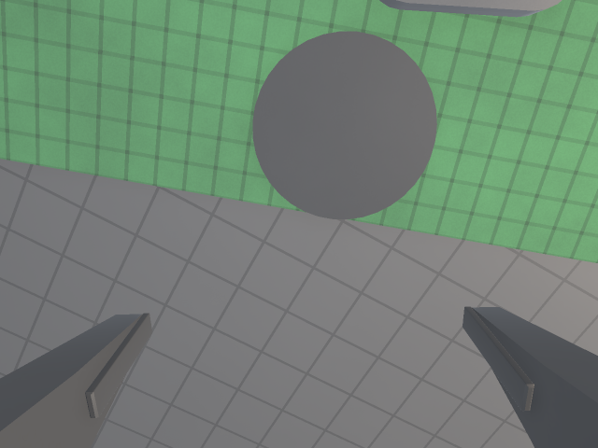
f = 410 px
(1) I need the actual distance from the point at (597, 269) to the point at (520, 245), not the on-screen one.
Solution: 1.9 inches
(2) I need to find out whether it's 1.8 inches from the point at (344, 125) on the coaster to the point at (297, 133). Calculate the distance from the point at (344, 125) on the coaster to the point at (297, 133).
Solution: 0.9 inches
